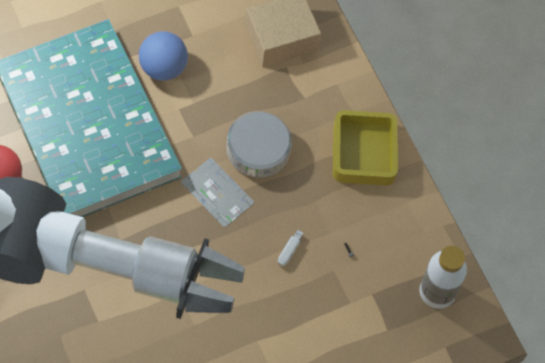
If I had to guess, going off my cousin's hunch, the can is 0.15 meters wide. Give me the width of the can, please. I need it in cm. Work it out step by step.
Depth ≈ 215.5 cm
Edge pixels: (226, 144), (291, 144)
Size in pixels = 291 − 226 = 65 px
Focal length ≈ 1640 px
Actual size = depth × size in pixels / focal length = 215.5 × 65 / 1640 = 8.5 cm
